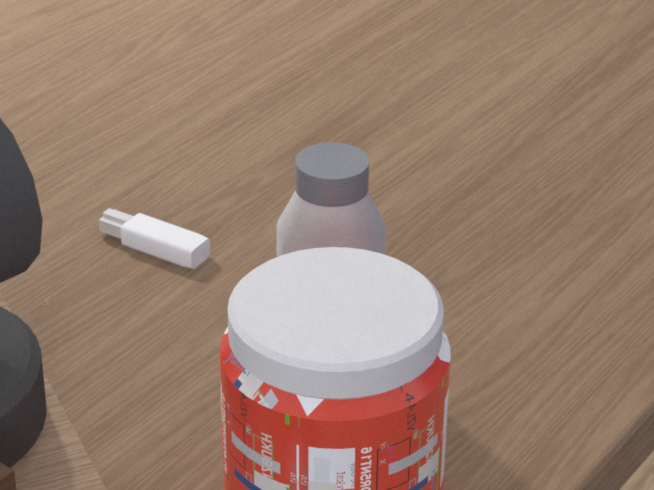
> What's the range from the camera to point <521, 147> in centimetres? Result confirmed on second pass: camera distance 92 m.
Roughly 92 cm. The 92 m figure must have the wrong number or unit.
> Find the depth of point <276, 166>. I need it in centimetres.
Point <276, 166> sits about 90.2 cm away.
